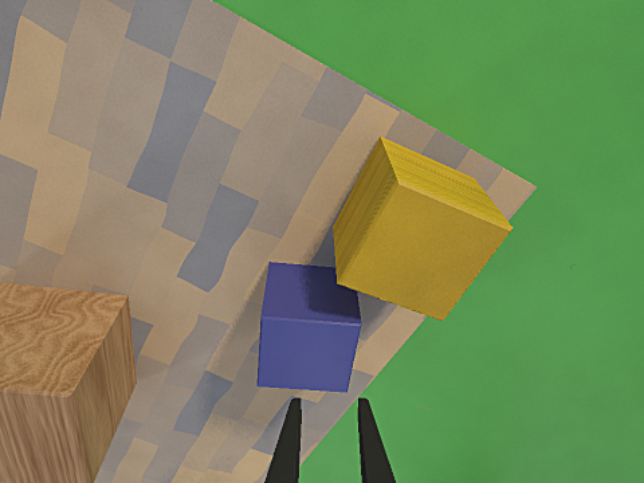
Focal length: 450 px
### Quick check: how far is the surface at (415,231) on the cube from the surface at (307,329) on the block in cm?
5.5 centimetres

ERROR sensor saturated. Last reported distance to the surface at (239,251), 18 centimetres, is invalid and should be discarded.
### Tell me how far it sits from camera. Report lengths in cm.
19 centimetres

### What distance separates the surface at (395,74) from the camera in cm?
15.5 centimetres

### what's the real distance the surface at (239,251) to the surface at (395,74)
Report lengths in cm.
9.3 centimetres

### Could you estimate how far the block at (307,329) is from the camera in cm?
16.5 centimetres

